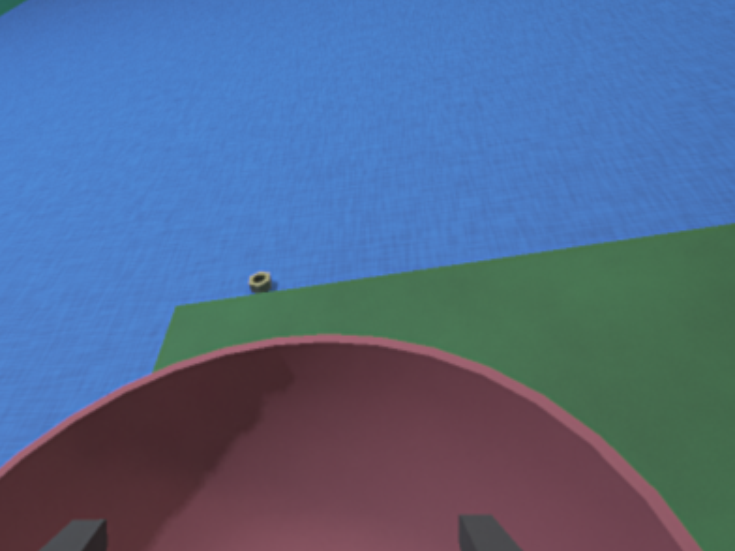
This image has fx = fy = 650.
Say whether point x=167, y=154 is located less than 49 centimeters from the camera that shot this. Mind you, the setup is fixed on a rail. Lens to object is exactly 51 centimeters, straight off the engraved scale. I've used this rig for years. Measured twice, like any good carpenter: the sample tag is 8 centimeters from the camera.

no

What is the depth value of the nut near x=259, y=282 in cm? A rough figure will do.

35

